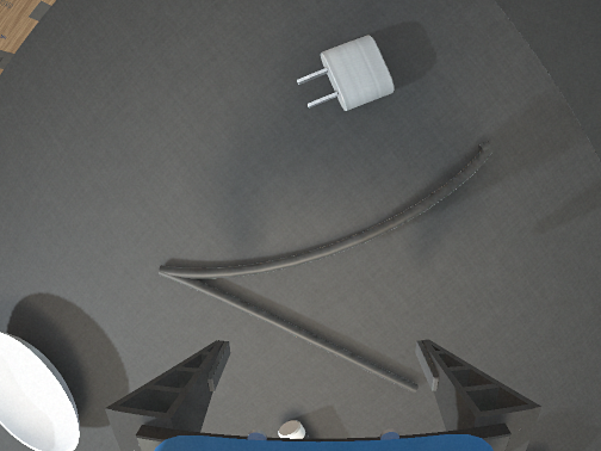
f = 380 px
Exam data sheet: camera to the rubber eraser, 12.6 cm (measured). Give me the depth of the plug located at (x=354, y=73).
16.4 cm
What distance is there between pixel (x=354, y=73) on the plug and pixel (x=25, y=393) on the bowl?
31.8 cm
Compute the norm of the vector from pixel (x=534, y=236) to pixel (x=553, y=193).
2.8 cm
